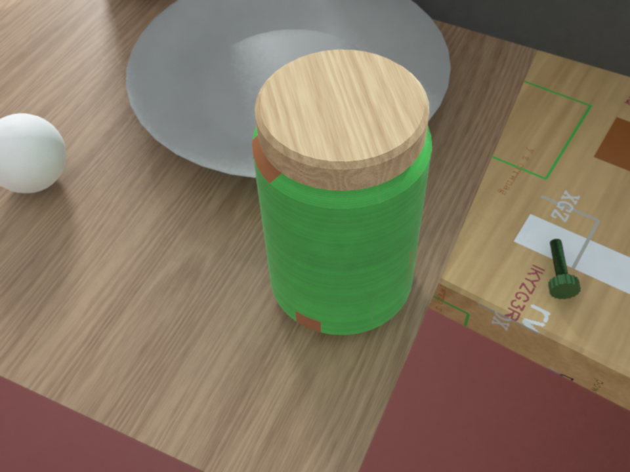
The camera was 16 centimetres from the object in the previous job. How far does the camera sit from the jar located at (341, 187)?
About 25.3 centimetres from the camera.
